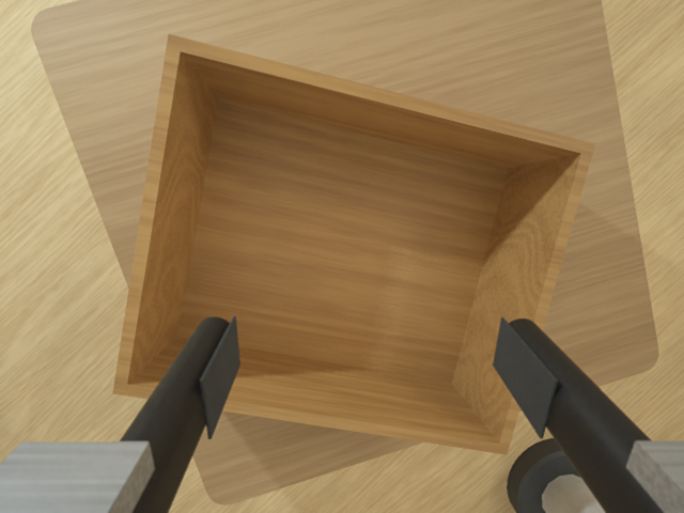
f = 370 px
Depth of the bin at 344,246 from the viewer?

306 millimetres

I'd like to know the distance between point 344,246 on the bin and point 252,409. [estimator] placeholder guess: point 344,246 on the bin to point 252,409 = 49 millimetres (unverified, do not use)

141 millimetres

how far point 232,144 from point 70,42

136 millimetres

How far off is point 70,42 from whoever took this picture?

273 millimetres

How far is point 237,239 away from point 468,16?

256 millimetres

